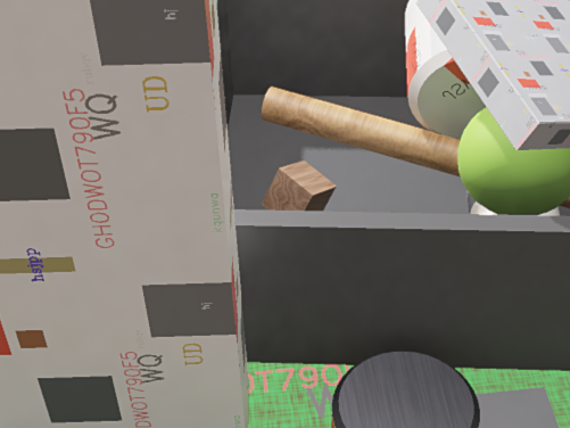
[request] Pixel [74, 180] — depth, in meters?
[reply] 0.44 m
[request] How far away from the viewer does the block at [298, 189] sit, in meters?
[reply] 0.624 m
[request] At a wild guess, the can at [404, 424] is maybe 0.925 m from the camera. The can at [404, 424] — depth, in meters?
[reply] 0.558 m
